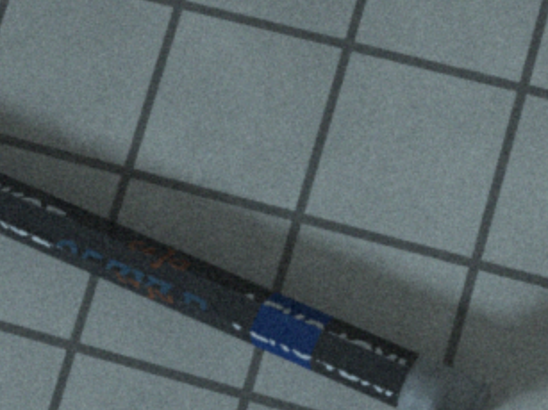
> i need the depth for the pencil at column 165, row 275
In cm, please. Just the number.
13.9
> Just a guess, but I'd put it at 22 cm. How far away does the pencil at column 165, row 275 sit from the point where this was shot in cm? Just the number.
13.9
